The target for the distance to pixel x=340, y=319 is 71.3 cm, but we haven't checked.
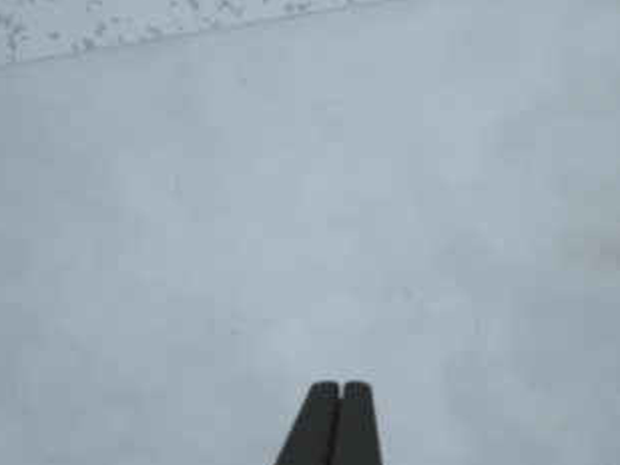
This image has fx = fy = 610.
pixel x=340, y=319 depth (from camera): 23.1 cm.
